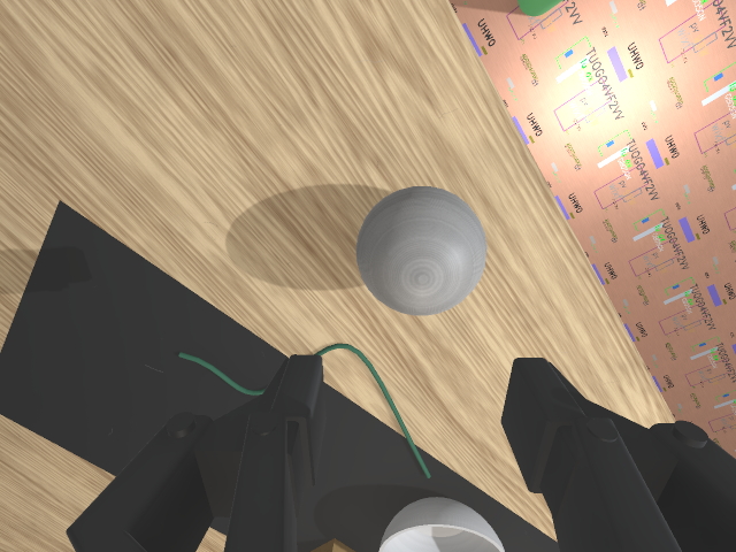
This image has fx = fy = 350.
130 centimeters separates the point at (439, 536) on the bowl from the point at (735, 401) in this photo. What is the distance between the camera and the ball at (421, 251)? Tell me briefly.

That's 13.3 centimeters.

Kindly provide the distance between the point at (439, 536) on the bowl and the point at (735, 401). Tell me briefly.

Straight line: 130 centimeters.

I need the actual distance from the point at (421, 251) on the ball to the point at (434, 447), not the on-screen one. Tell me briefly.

18.5 centimeters

